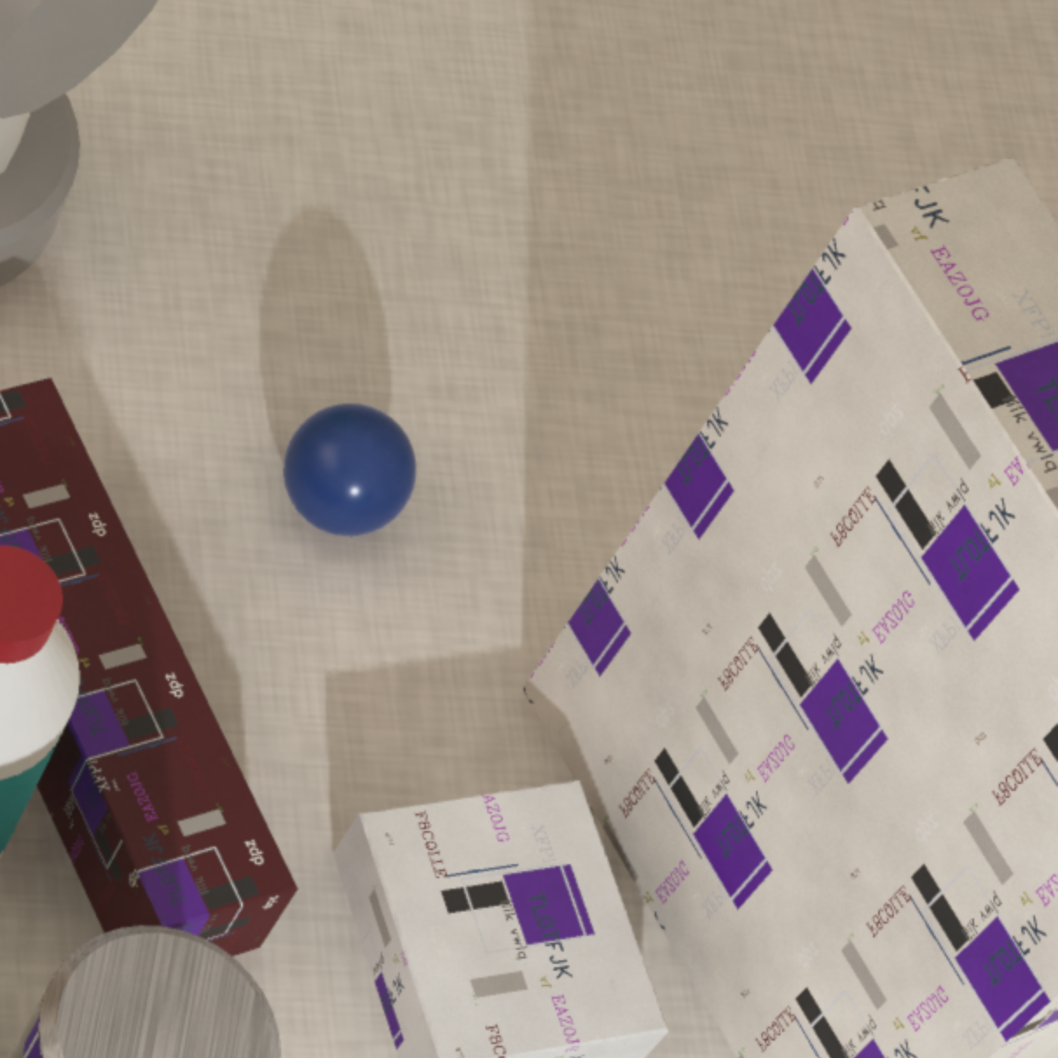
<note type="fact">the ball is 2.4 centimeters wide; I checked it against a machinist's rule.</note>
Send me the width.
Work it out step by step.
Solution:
Real span ~ 2.4 cm (as stated)
No estimate is needed, so the answer is 2.4 cm.
